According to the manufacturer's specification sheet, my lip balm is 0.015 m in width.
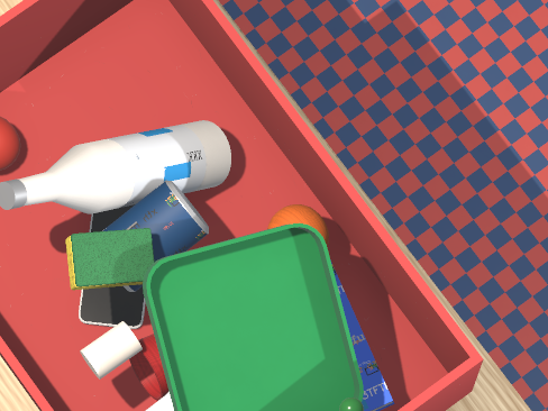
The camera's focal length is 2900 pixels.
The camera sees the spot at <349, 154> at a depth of 4.23 m.
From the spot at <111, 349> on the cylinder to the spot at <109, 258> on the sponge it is 0.1 m.
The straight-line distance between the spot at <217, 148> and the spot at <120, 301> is 0.2 m.
